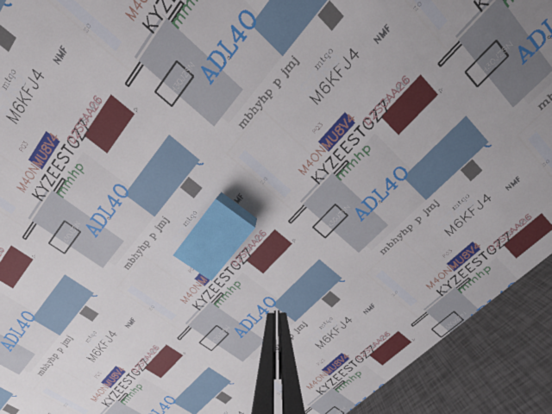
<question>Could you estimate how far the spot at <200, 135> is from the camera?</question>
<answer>roughly 19.3 centimeters</answer>
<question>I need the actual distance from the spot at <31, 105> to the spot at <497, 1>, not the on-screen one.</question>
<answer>roughly 32.6 centimeters</answer>
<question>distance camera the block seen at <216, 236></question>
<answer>roughly 19.2 centimeters</answer>
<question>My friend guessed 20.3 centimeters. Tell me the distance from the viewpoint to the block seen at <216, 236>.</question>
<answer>roughly 19.2 centimeters</answer>
